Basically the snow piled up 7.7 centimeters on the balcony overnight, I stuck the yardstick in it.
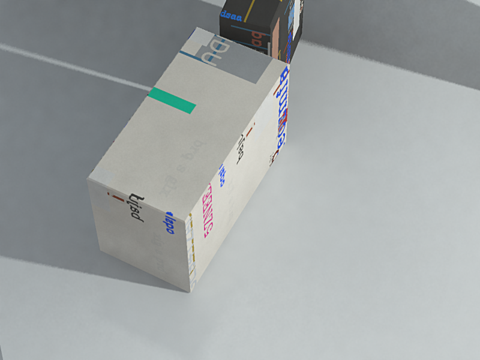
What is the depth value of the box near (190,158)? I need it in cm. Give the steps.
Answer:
True span ≈ 14.3 cm
Opposite edges: (122, 260), (255, 50)
Span in the image = sqrt((255 - 122)^2 + (260 - 50)^2) = 249 px
Focal length ≈ 1220 px
Distance from the camera = focal length * true span / span in the image = 1220 * 14.3 / 249 = 70.1 cm
